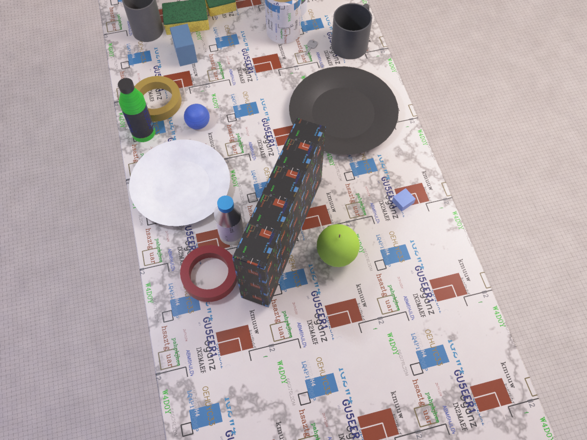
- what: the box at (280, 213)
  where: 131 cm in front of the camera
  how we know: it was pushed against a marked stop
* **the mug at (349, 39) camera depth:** 175.1 cm
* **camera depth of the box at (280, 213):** 131 cm
